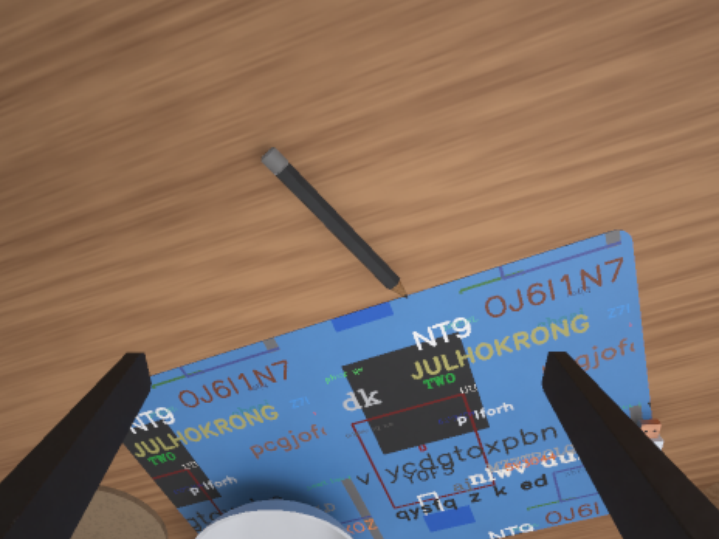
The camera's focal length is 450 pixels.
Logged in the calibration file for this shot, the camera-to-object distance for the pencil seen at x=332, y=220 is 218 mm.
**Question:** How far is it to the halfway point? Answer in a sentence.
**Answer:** It works out to 109 mm.

